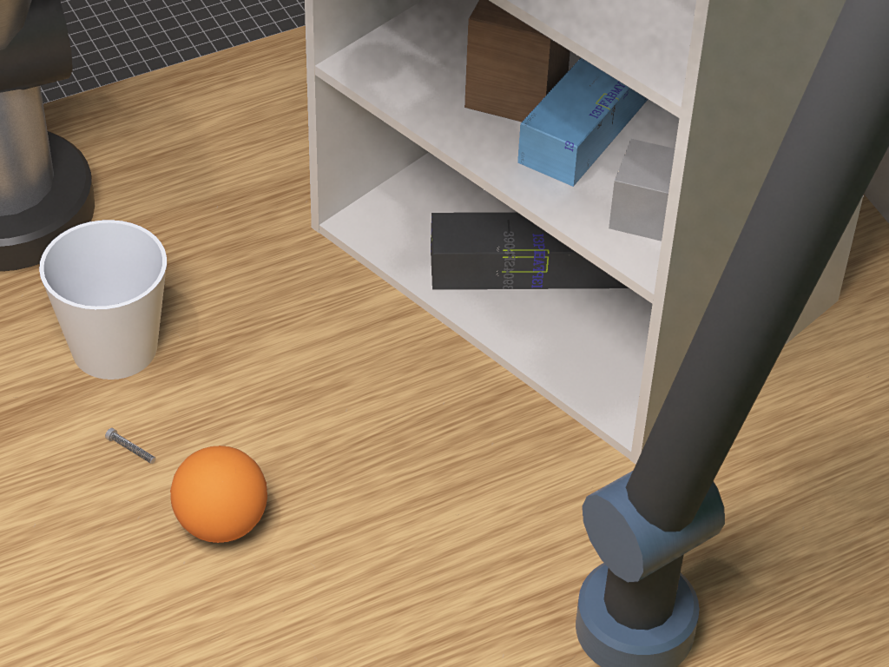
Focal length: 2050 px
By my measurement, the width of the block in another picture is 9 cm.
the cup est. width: 8 cm.
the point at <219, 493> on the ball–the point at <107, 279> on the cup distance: 24 cm.
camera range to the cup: 154 cm.
